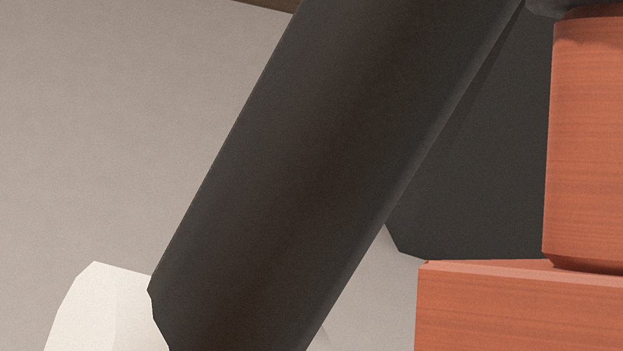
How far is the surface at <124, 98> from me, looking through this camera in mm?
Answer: 3258 mm.
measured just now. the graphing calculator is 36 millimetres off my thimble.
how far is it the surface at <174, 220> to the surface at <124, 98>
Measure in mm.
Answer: 477 mm.
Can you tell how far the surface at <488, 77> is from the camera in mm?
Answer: 3035 mm.
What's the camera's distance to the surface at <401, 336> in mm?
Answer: 2836 mm.
